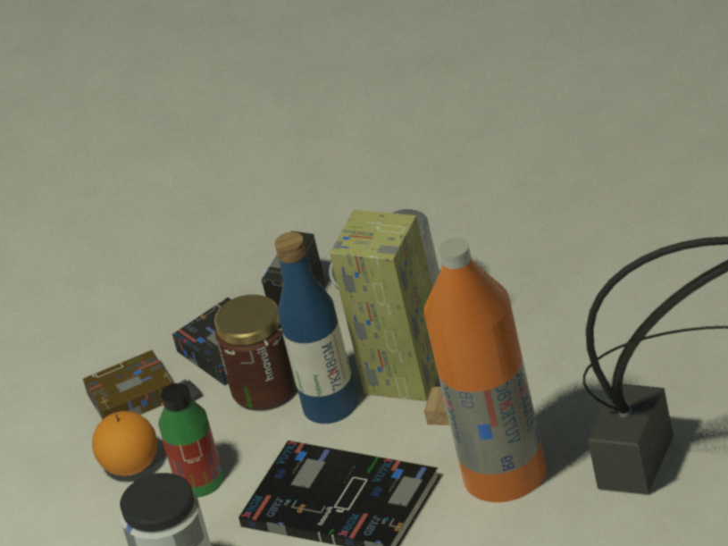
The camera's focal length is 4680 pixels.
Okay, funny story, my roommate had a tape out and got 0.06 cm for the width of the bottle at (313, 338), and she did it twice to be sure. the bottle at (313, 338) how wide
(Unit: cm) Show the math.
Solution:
0.06 cm can't be right, so I'll go by the picture.
Distance from the camera ≈ 491.9 cm
Opposite edges: (283, 334), (338, 320)
Size in the image = √((338 − 283)² + (334 − 320)²) = 57 px
Real size = distance from the camera × size in the image / focal length = 491.9 × 57 / 4680 = 6.0 cm
